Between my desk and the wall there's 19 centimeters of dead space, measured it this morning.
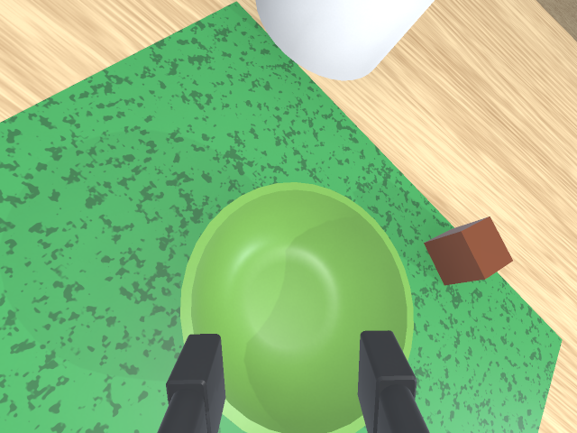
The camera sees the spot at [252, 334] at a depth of 12.3 centimeters.
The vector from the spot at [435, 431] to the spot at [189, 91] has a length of 18 centimeters.
